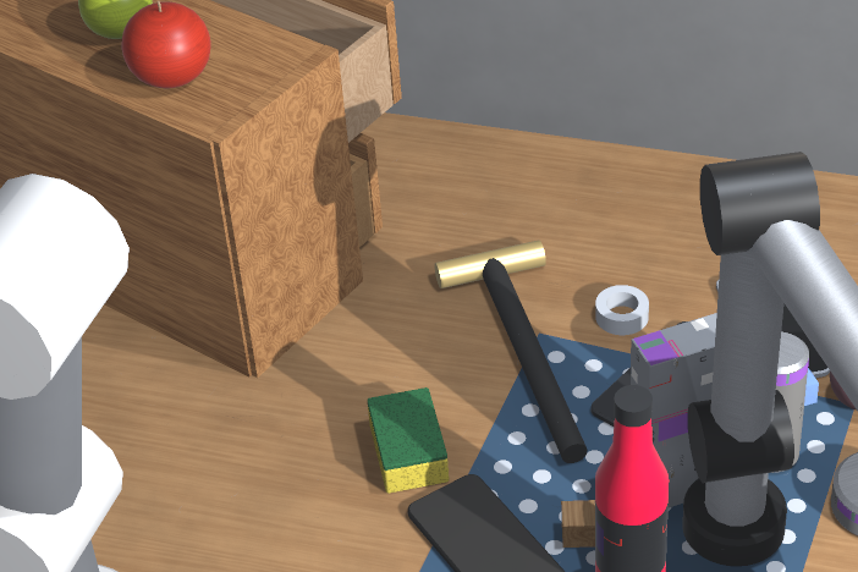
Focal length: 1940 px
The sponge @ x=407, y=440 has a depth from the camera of 6ft.
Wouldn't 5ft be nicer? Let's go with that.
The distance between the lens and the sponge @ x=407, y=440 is 6ft.
